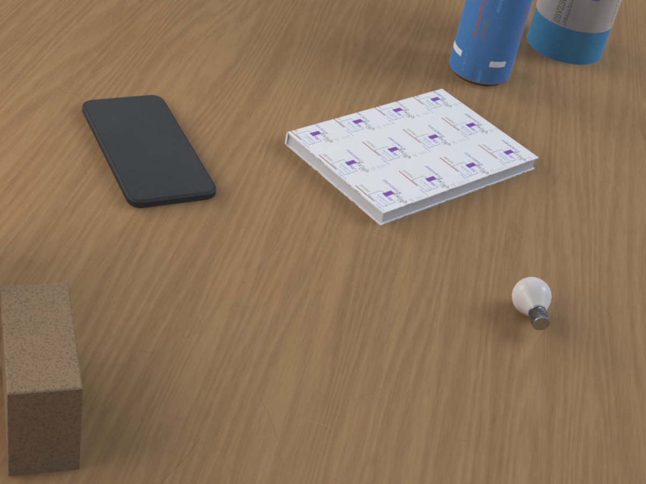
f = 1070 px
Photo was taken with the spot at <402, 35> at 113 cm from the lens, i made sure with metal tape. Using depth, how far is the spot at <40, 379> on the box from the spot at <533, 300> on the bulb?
approx. 37 cm
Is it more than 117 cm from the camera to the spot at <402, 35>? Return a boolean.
false
